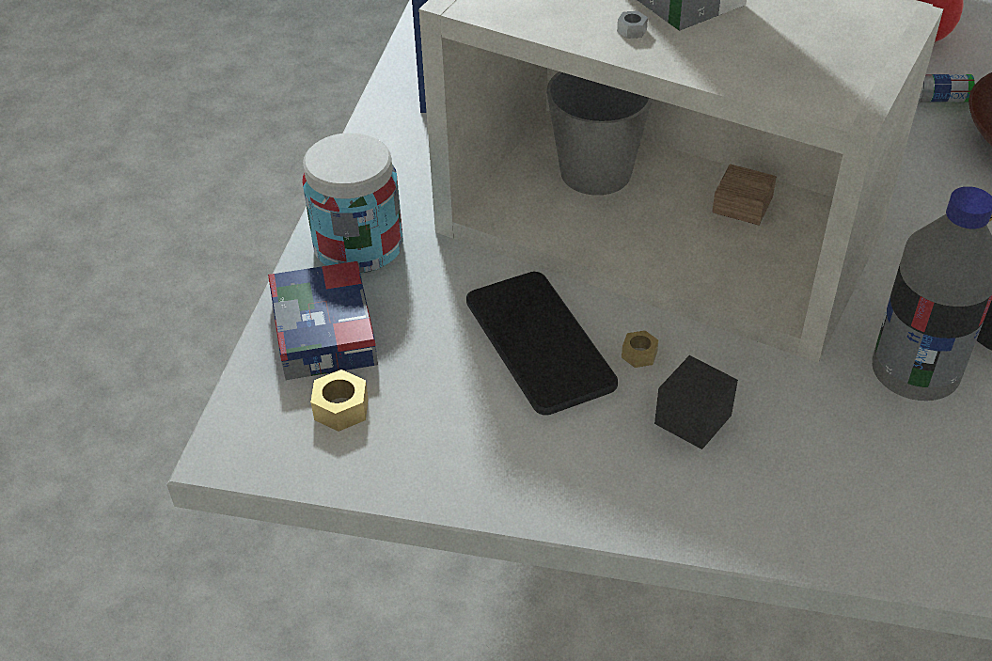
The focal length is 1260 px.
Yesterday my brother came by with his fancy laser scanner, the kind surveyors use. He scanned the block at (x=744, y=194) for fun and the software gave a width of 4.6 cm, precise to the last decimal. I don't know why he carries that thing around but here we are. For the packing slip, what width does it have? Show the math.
Real span = 4.6 cm (as stated)
Answer: 4.6 cm
